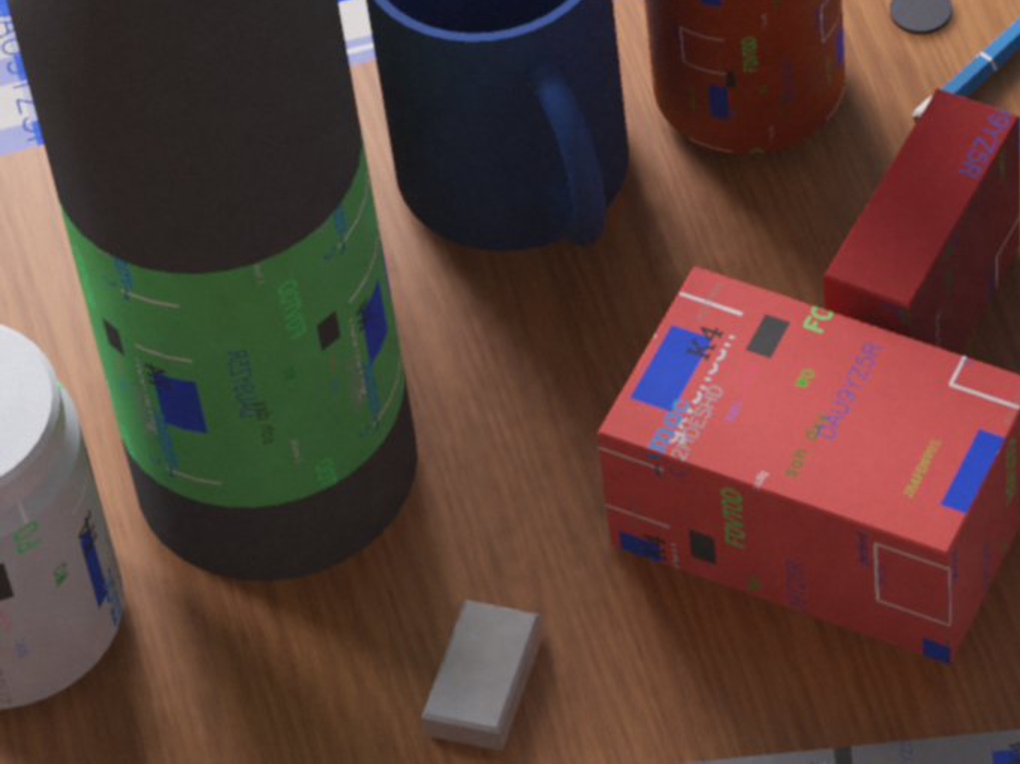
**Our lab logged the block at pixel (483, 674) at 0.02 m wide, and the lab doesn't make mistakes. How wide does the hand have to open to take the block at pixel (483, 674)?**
It's 0.02 m, as stated.

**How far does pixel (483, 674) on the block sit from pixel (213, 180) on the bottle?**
It comes to 0.15 m.

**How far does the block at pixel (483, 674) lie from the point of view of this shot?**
The depth is 1.05 m.

